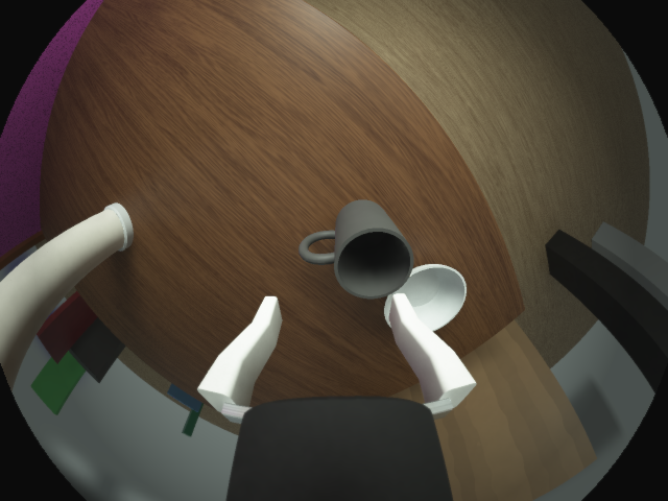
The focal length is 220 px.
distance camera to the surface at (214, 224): 0.271 meters
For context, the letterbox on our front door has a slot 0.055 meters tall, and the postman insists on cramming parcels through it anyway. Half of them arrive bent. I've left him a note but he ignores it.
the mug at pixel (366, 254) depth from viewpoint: 0.267 meters
